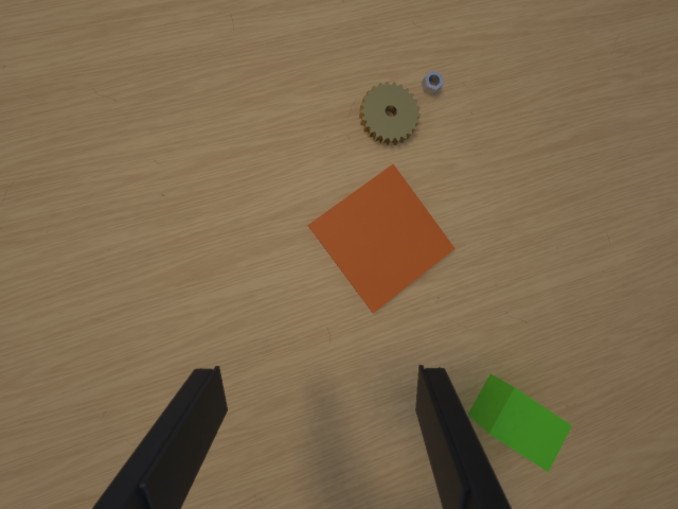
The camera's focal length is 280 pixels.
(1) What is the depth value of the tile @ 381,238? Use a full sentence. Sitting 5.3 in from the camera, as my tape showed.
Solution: The range from the camera to the tile @ 381,238 is 5.3 in.
